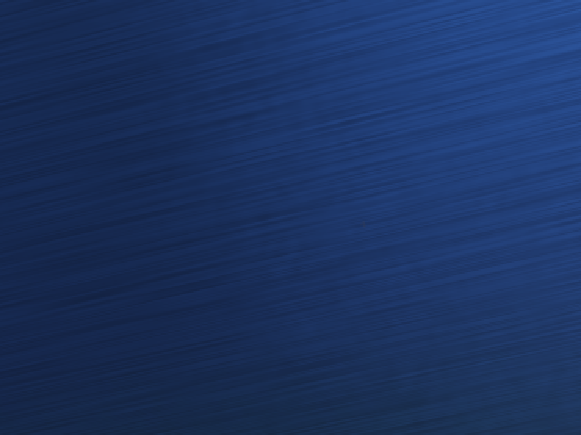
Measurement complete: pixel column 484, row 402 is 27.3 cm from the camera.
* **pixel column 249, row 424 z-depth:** 26.8 cm
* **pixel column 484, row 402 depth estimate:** 27.3 cm
